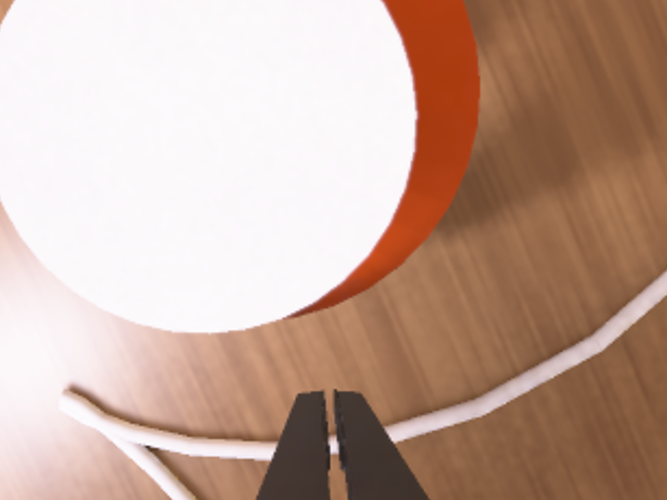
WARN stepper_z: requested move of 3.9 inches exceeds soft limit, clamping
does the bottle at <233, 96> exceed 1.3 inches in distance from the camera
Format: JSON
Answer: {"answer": true}
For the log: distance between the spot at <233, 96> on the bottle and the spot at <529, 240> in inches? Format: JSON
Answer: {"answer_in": 5.9}
